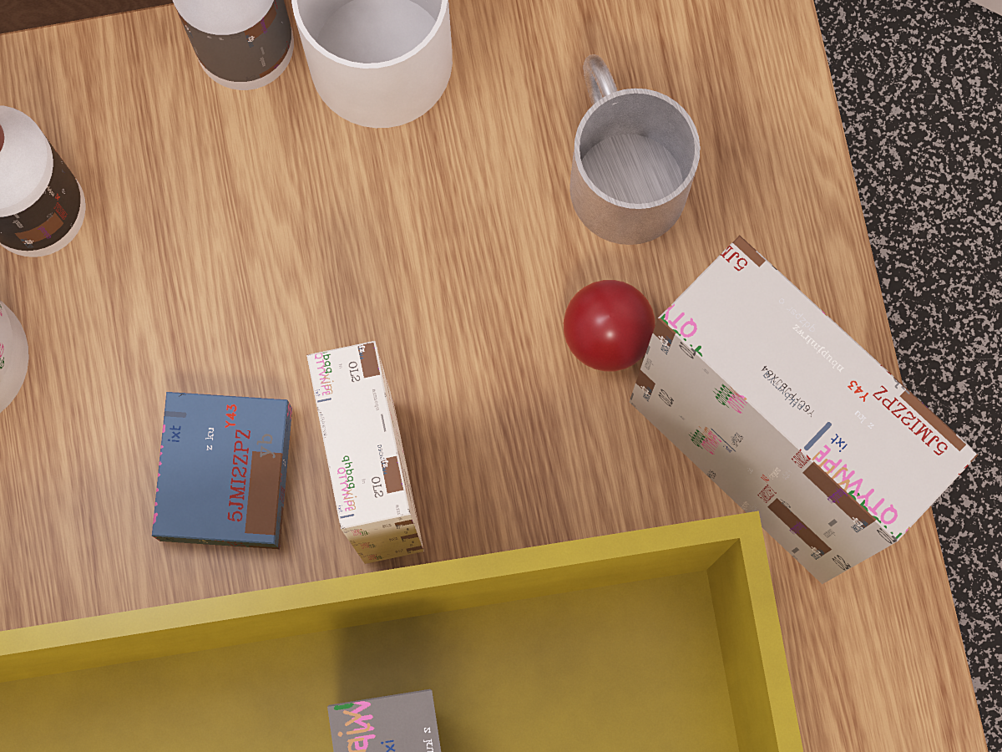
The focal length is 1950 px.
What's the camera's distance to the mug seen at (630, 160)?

Roughly 47.8 inches

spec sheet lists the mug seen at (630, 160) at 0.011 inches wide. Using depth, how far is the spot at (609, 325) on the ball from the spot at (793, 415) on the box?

Roughly 8.2 inches

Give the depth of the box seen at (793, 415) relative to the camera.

Roughly 37.6 inches

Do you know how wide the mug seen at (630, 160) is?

About 3 inches, going by the photo. Is 0.011 inches a typo?

